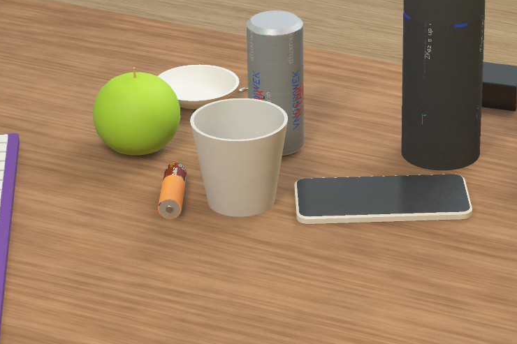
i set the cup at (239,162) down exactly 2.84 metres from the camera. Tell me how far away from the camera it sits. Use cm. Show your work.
Distance from the camera = 284.0 cm (given)
So the depth is 284.0 cm.
